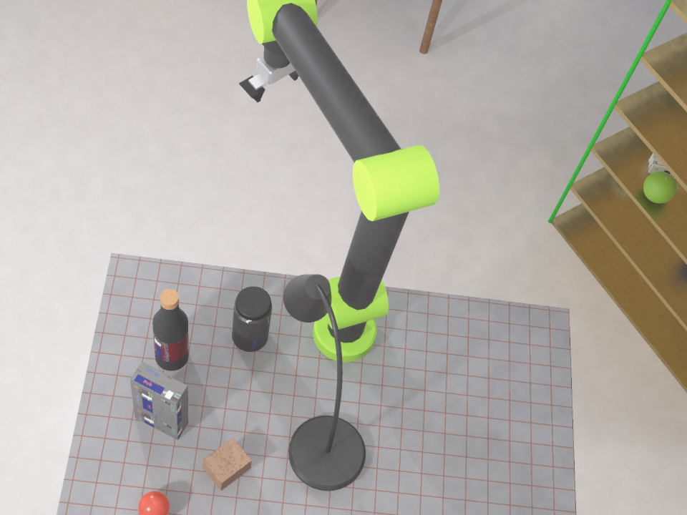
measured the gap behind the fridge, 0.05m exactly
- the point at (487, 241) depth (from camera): 3.2m
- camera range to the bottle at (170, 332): 1.84m
